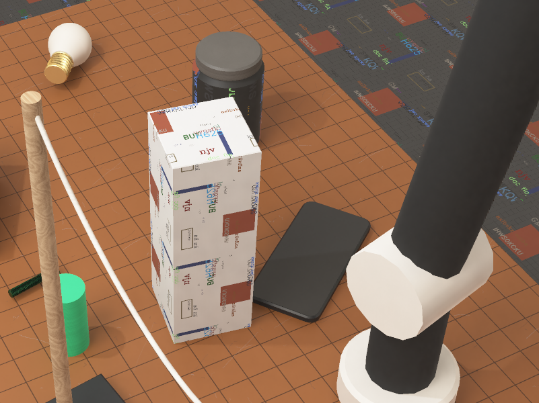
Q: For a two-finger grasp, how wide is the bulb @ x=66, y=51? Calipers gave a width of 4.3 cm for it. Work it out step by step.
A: True span ≈ 4.3 cm (from the question)
There's nothing to calculate: the width is 4.3 cm.
